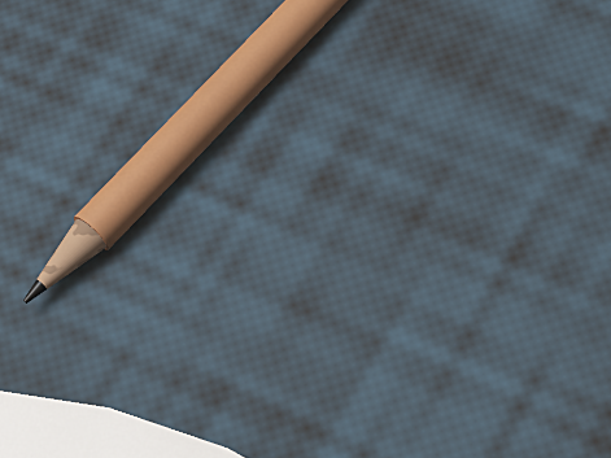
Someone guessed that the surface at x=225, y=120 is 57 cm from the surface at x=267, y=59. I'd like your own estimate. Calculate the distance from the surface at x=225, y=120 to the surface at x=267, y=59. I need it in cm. 1.4
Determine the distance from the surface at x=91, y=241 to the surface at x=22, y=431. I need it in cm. 4.1
